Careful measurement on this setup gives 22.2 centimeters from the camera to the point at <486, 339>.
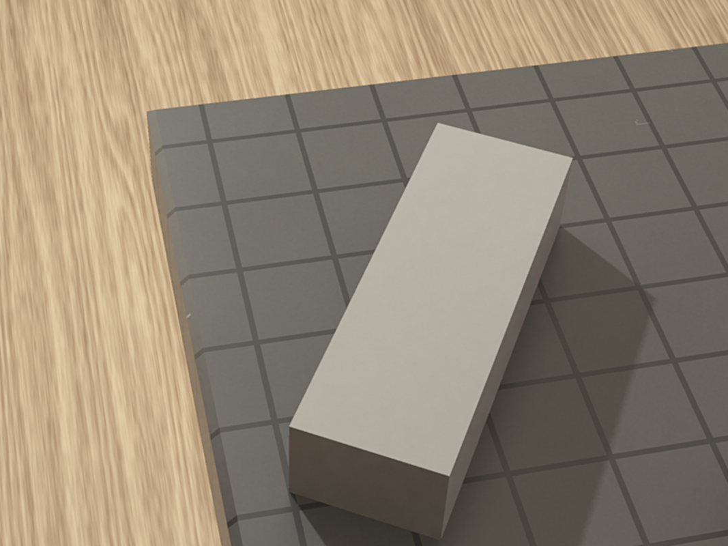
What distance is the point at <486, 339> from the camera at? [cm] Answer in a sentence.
The stated value is 22.2 centimetres.
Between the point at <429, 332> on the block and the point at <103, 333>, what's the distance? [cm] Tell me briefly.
92.3 centimetres
